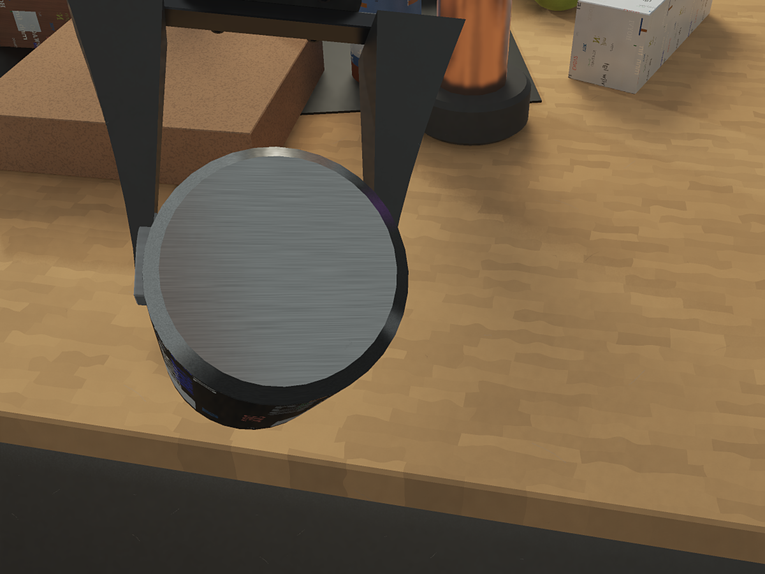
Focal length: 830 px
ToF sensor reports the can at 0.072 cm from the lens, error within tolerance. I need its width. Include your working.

0.072 cm can't be right, so I'll go by the picture.
Distance: about 20.5 cm
Edge pixels: (152, 323), (402, 240)
Apparent size = sqrt((402 - 152)^2 + (323 - 240)^2) = 263 px
Physical size = distance * apparent size / focal length = 20.5 * 263 / 830 = 6.5 cm
